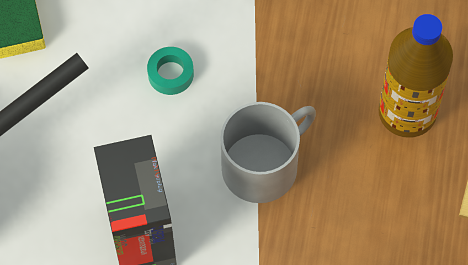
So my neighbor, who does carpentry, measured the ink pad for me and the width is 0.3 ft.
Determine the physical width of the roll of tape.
The roll of tape measures 0.2 ft across.
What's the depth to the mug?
Relative to the camera, the mug sits at a depth of 5.7 ft.
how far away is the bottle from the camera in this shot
Measured from the camera, the bottle is 5.3 ft away.
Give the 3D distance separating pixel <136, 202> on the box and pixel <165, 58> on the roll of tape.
The vector from pixel <136, 202> on the box to pixel <165, 58> on the roll of tape has a length of 0.9 ft.
